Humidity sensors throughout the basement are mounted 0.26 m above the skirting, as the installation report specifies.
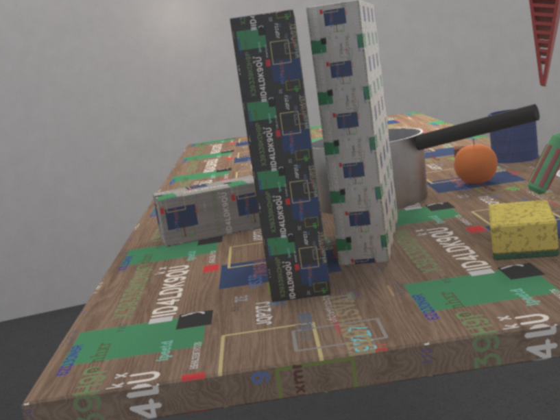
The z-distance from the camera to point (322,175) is 1.088 m.
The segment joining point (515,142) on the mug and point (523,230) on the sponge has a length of 0.539 m.
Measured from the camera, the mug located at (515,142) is 1.269 m away.
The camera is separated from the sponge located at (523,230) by 0.767 m.
